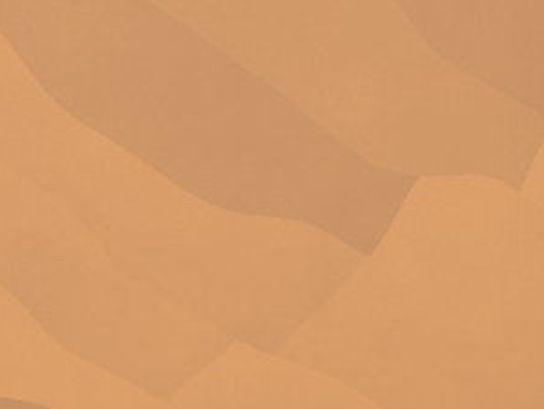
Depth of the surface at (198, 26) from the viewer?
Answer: about 125 mm
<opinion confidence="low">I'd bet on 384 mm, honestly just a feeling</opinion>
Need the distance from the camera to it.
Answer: about 125 mm
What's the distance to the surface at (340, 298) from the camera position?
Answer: about 147 mm
